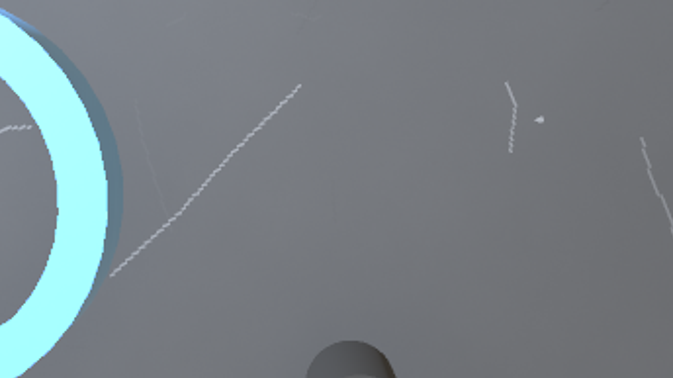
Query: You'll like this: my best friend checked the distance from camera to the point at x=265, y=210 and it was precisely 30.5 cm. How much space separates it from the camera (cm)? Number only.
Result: 30.5
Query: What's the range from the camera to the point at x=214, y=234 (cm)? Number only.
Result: 30.5
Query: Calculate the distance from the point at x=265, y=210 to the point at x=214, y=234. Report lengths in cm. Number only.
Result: 1.6
